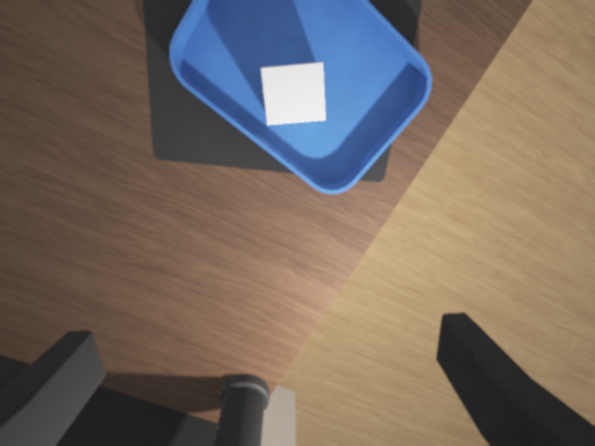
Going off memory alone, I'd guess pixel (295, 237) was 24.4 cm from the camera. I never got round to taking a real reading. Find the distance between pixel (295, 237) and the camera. Pixel (295, 237) is at a depth of 45.6 cm.
